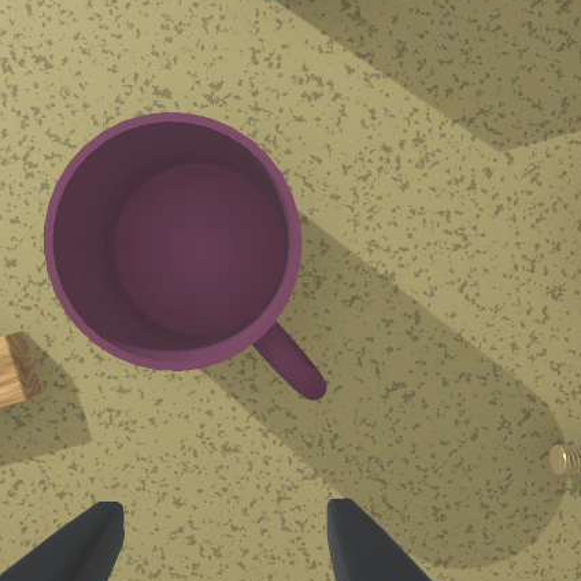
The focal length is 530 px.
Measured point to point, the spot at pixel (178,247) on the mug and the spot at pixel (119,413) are 0.08 meters apart.
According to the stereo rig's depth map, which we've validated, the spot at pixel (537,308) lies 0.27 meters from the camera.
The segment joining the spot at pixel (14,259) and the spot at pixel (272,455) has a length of 0.16 meters.
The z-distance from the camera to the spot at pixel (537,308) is 0.27 meters.
